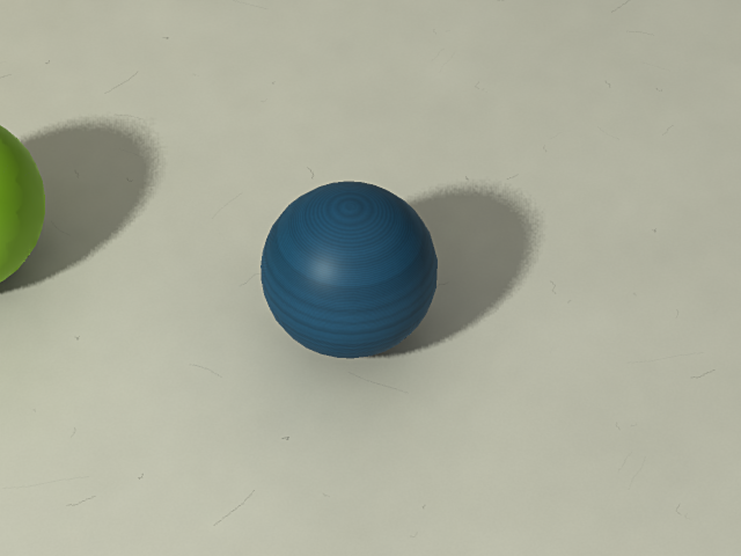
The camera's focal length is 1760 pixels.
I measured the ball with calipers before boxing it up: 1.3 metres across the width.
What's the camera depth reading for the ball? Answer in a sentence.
The ball sits about 0.54 metres away.
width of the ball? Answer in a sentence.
That 1.3 metres doesn't fit this picture. I'd estimate 0.06 metres.
